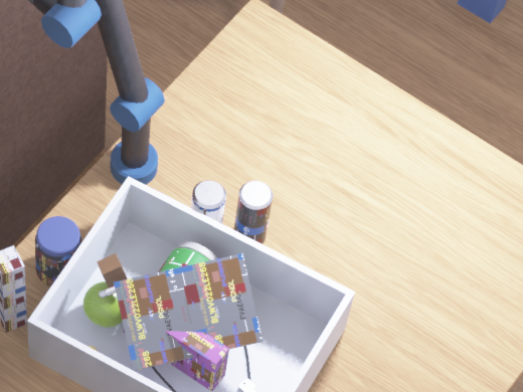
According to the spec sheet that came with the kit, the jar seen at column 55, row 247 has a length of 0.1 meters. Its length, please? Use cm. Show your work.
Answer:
Physical size: about 10.0 cm, as given
So the length is 10.0 cm.
